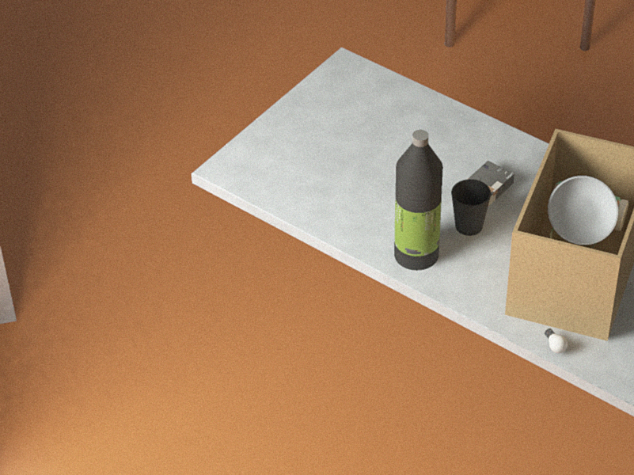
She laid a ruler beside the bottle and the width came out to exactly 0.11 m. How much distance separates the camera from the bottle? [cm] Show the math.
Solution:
True size ≈ 11.0 cm, as given
Opposite edges: (395, 199), (441, 200)
Size in pixels = √((441 - 395)² + (200 - 199)²) = 46 px
Focal length ≈ 1690 px
Distance from the camera = focal length × true size / size in pixels = 1690 × 11.0 / 46 = 404.1 cm
